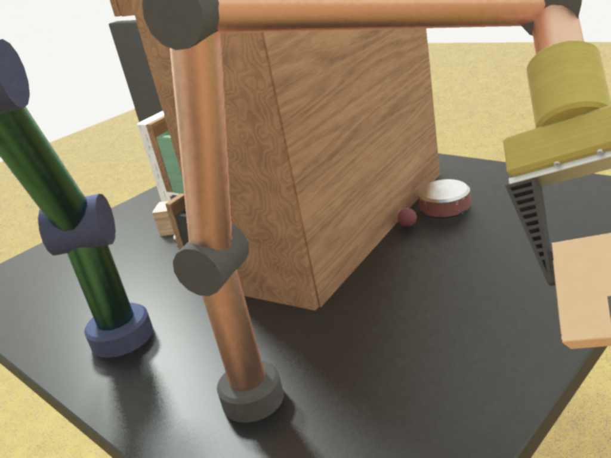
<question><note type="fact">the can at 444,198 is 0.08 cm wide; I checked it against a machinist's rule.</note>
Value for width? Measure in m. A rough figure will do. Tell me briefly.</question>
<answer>That 0.08 cm doesn't fit this picture. I'd estimate 0.08 m.</answer>
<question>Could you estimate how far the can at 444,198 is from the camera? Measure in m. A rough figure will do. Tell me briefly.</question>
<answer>Depth: 1.02 m.</answer>
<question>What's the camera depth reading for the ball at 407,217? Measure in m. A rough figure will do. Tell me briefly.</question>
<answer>It's roughly 1.02 m from the lens.</answer>
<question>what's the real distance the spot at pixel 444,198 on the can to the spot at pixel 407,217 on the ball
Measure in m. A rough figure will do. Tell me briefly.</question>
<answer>Roughly 0.07 m.</answer>
